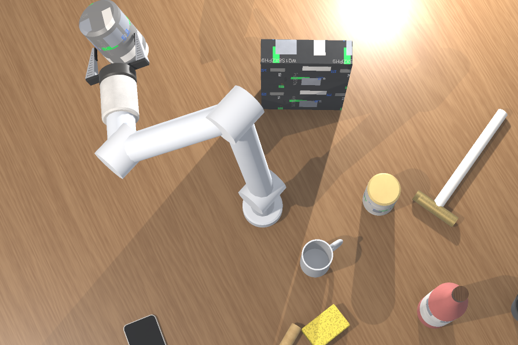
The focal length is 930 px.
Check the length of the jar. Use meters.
0.14 meters

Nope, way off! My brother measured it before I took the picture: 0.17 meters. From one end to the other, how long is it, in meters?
0.17 meters

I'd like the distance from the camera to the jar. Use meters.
2.21 meters

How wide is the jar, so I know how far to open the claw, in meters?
0.1 meters

